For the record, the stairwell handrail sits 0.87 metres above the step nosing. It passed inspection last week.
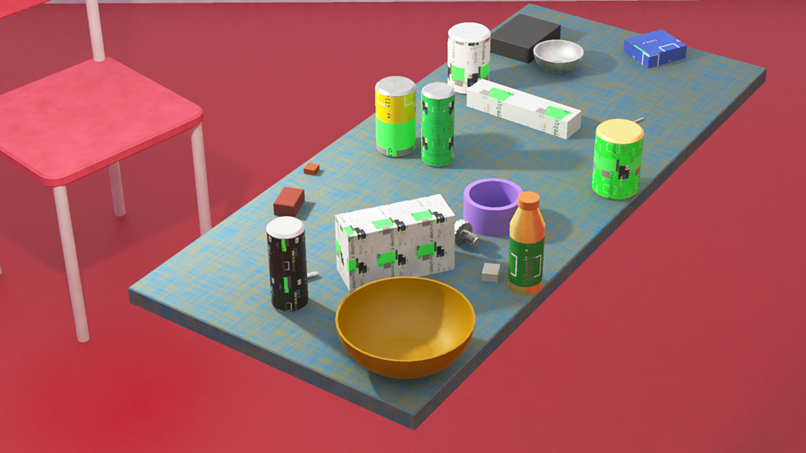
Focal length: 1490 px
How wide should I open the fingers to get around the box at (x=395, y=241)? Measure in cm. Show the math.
Depth ≈ 216.0 cm
Endpoints: (388, 205), (402, 276)
Size in pixels = √((402 - 388)² + (276 - 205)²) = 72 px
Real size = depth × size in pixels / focal length = 216.0 × 72 / 1490 = 10.4 cm
